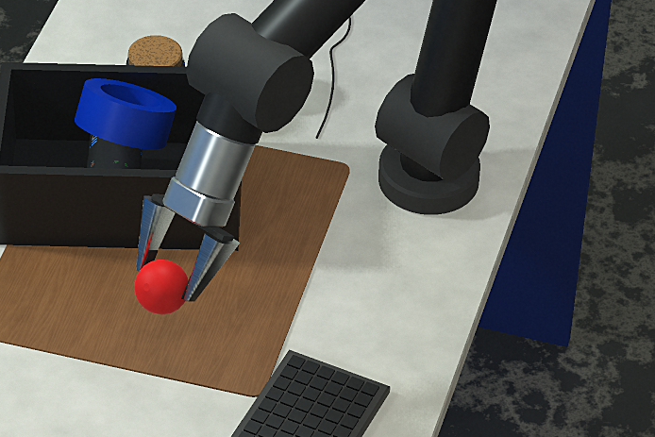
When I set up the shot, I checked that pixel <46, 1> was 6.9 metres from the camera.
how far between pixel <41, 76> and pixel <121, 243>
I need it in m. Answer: 0.33 metres
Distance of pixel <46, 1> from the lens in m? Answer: 6.9 metres
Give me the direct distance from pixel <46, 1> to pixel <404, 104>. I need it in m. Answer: 2.26 metres
